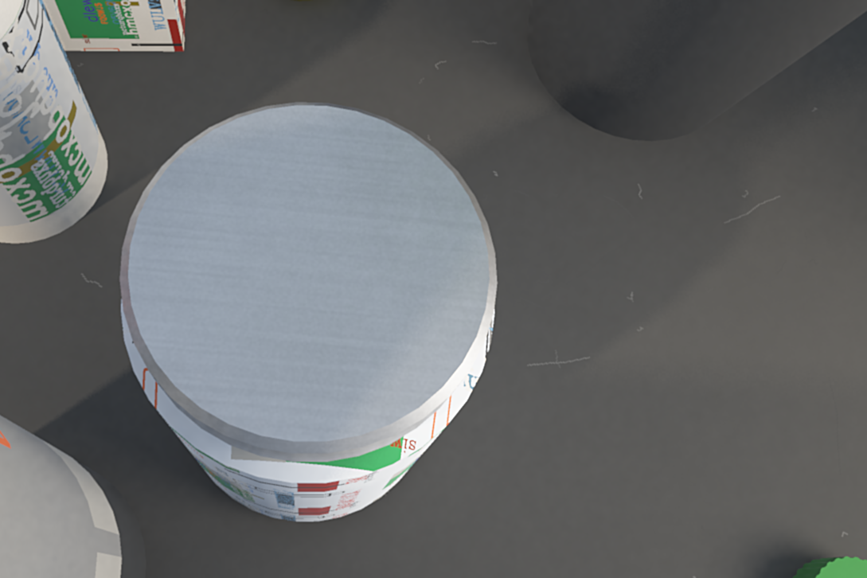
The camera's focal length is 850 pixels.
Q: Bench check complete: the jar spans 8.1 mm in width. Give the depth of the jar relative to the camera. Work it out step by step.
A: 8.1 mm can't be right, so I'll go by the picture.
Real span ~ 8.1 cm
Opposite edges: (173, 430), (445, 158)
Apparent span = sqrt((445 - 173)**2 + (430 - 158)**2) = 385 px
Depth = focal length * real span / apparent span = 850 * 8.1 / 385 = 17.9 cm
